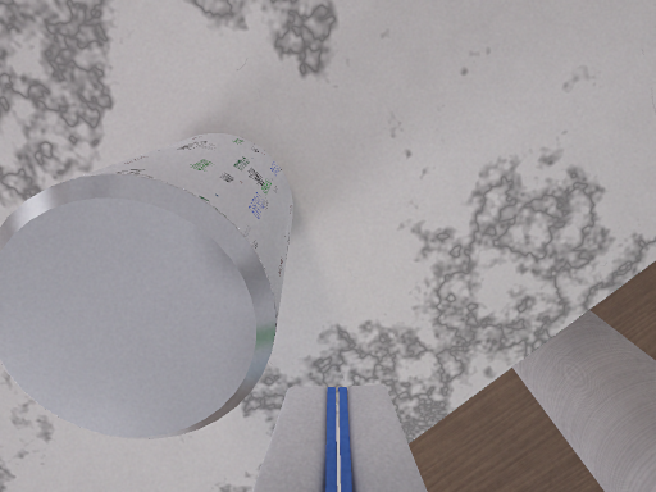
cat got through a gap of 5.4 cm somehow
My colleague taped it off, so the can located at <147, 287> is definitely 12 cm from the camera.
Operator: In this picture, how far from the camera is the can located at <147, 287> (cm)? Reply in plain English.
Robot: That's given as 12 cm.
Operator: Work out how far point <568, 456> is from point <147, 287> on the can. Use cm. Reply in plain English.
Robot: Straight line: 145.4 cm.
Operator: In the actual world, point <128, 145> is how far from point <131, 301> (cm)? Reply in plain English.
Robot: I get 15.5 cm.
